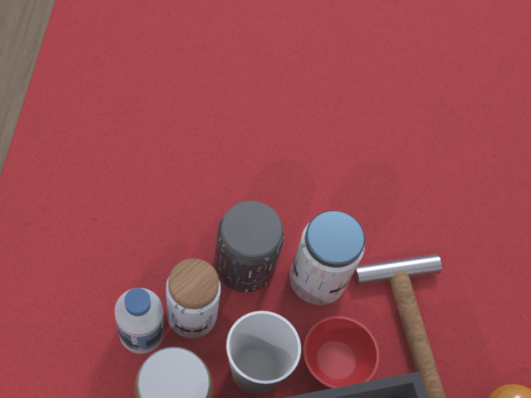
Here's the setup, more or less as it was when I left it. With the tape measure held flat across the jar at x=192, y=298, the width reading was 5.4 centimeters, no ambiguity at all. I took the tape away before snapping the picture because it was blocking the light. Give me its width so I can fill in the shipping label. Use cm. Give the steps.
Physical size ≈ 5.4 cm (your figure)
No estimate is needed, so the answer is 5.4 cm.
